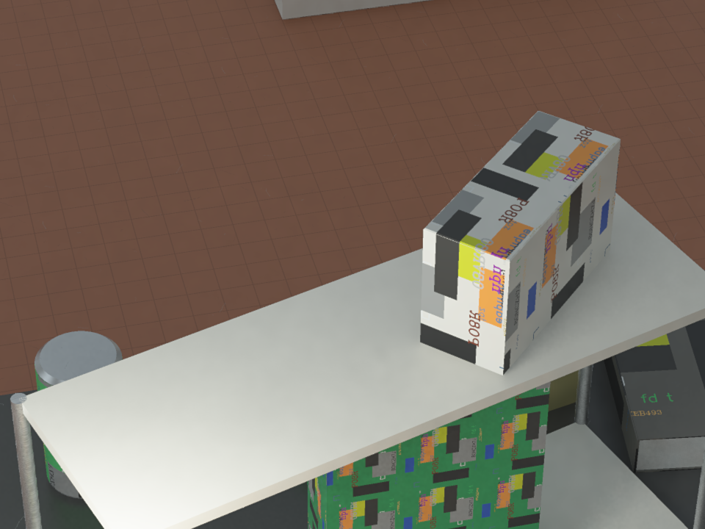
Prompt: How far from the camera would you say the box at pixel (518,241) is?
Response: about 146 centimetres

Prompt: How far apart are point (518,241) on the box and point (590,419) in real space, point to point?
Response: about 41 centimetres

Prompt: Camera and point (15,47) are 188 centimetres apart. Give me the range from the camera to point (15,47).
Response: 188 centimetres

